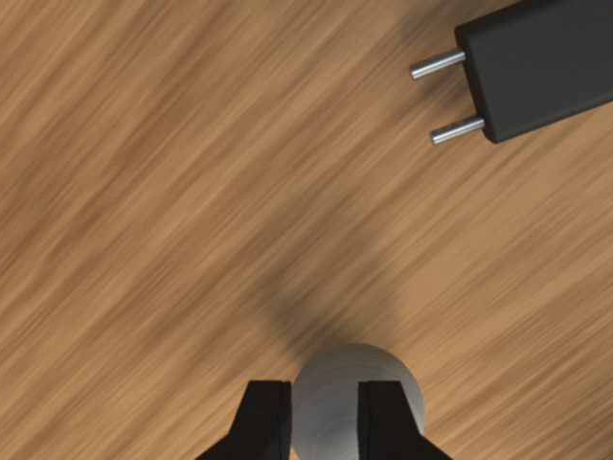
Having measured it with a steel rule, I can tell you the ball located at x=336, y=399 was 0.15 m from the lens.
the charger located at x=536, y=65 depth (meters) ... 0.137
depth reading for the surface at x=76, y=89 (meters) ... 0.158
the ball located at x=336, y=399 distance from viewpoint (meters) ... 0.15
